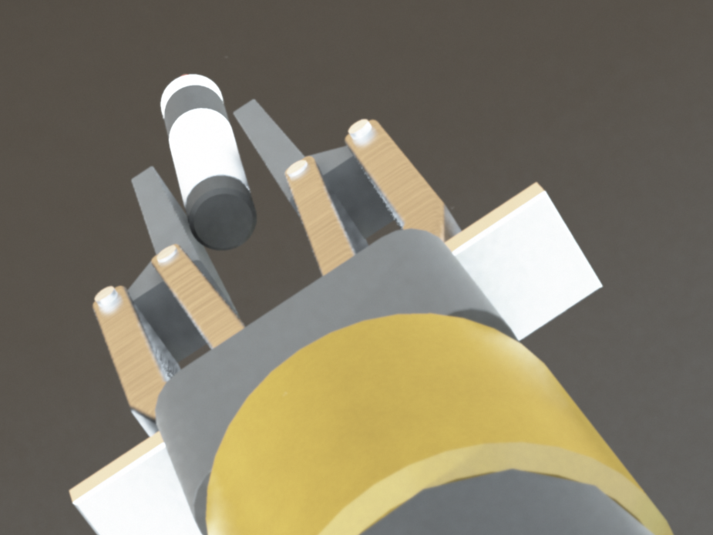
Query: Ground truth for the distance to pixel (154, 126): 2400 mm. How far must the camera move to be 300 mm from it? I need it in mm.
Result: 2100 mm
